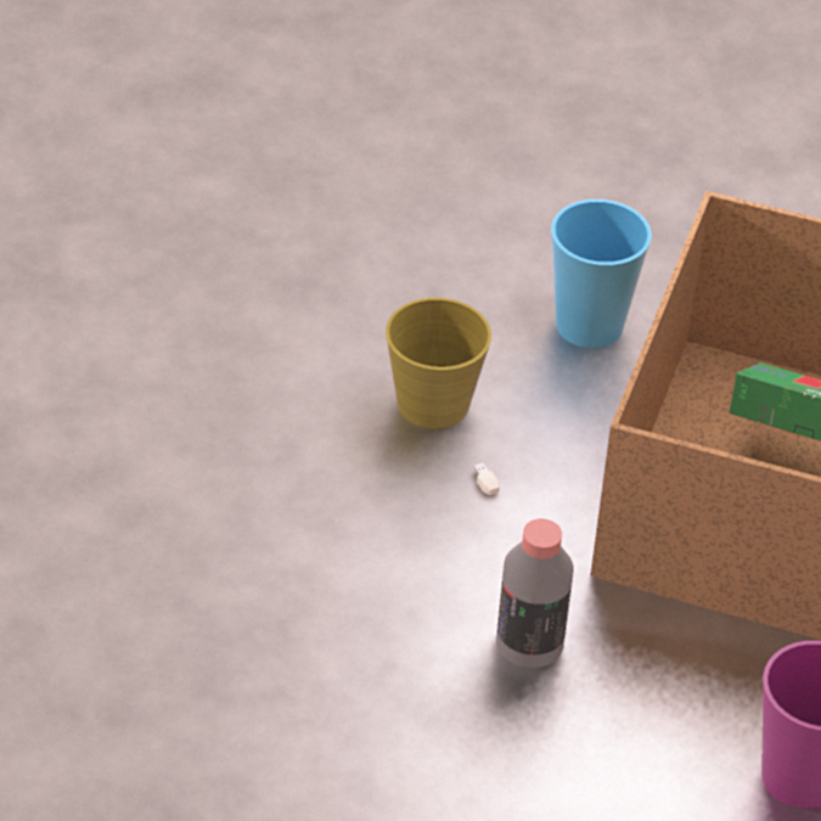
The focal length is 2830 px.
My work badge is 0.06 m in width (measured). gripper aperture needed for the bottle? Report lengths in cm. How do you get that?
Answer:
Distance from the camera ~ 216.4 cm
Edge pixels: (501, 589), (569, 596)
Size in pixels = sqrt((569 - 501)**2 + (596 - 589)**2) = 68 px
Physical size = distance from the camera * size in pixels / focal length = 216.4 * 68 / 2830 = 5.2 cm
